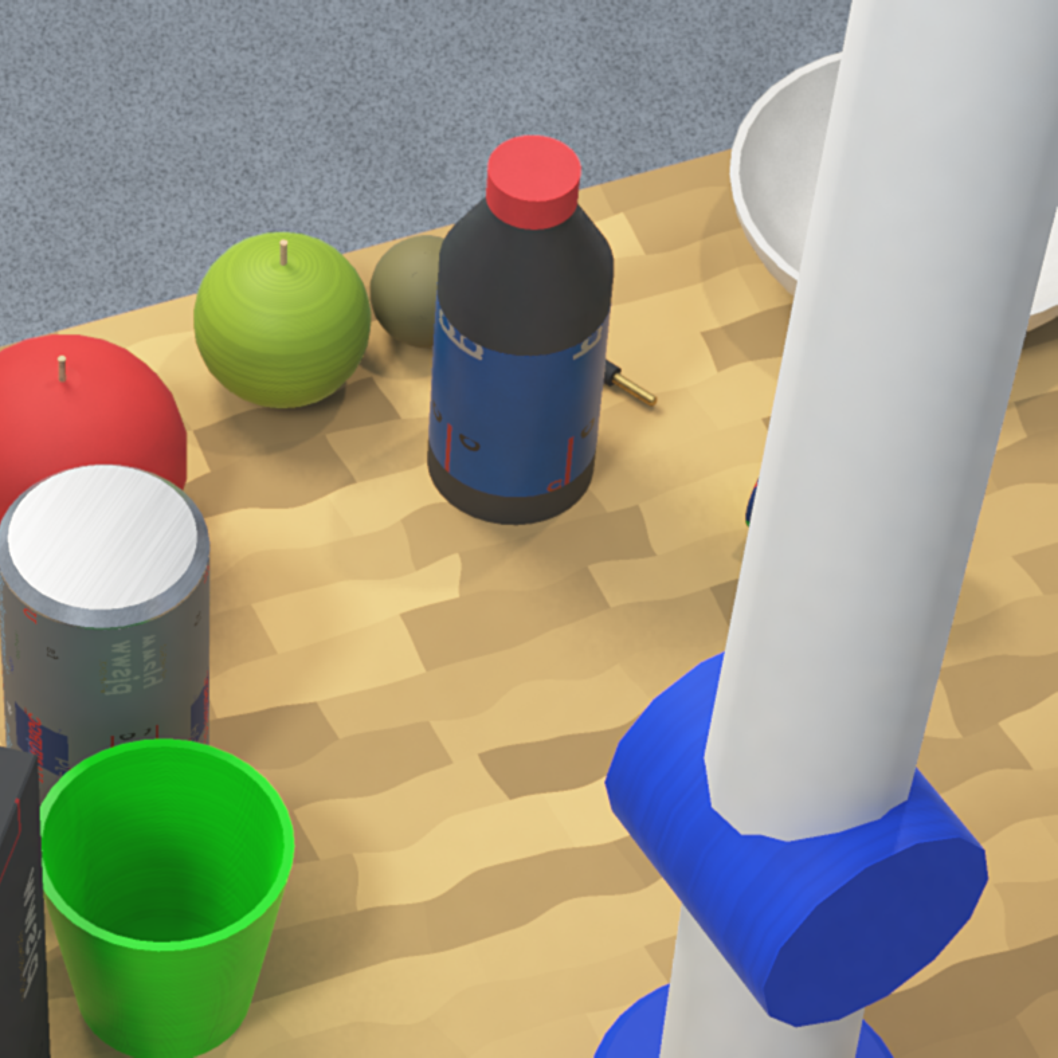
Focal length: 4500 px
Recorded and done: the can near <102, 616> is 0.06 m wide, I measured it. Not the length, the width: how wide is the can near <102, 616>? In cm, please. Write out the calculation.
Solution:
True size ≈ 6.0 cm (as stated)
No estimate is needed, so the answer is 6.0 cm.
